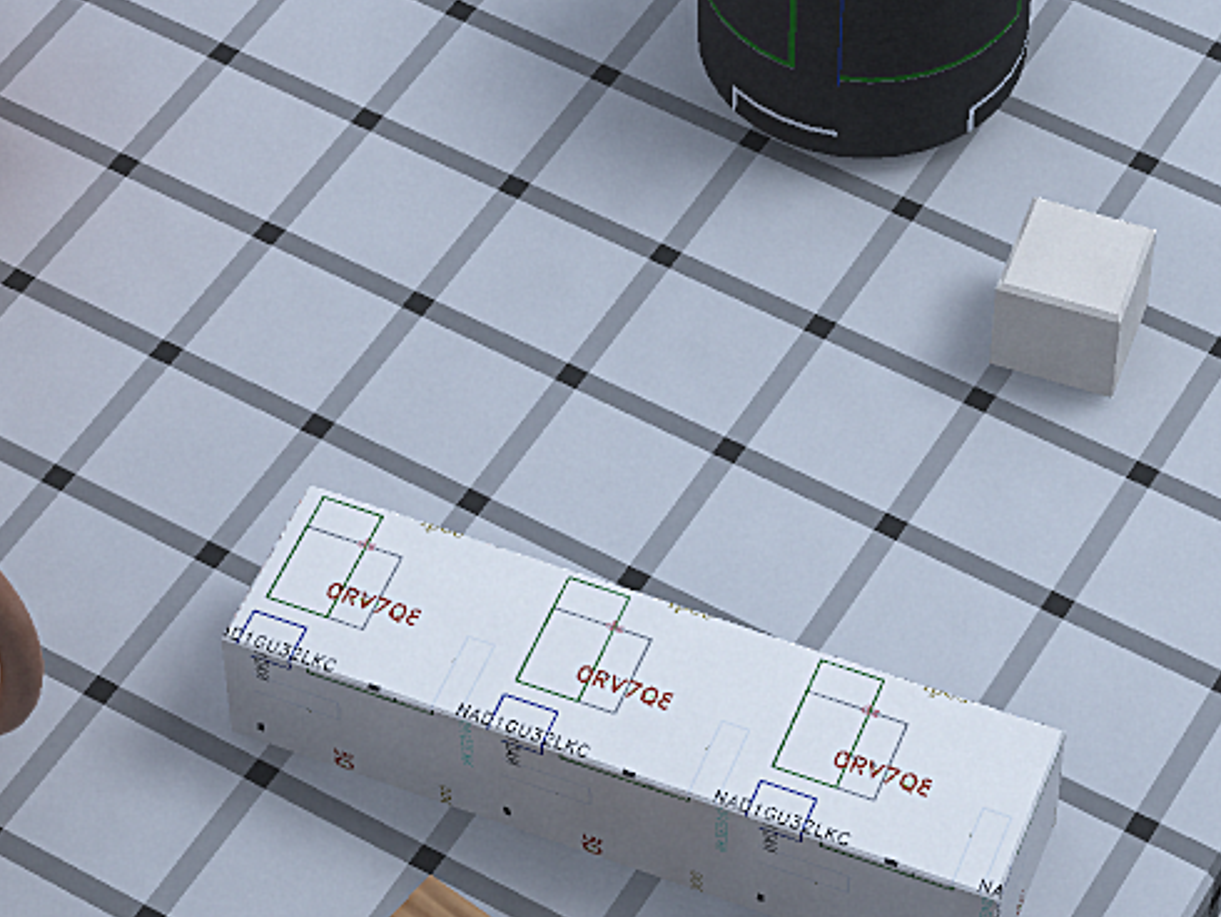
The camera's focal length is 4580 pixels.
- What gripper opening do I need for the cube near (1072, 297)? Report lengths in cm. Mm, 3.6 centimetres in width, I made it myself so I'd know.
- 3.6 cm
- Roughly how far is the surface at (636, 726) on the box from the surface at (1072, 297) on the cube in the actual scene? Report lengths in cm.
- 17.1 cm
